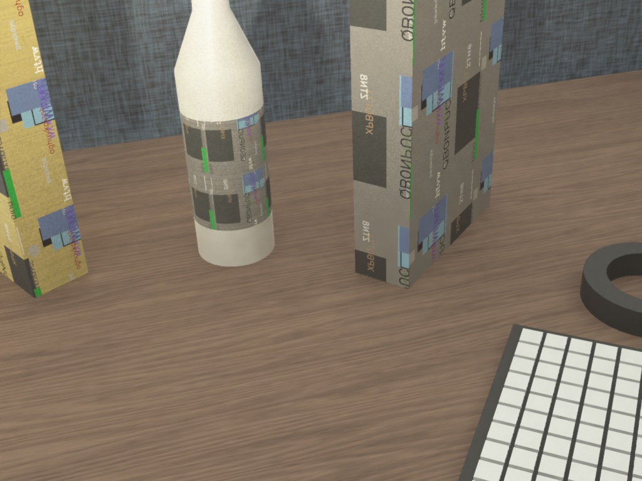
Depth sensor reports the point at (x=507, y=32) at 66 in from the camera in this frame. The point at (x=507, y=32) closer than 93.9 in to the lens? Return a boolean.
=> True
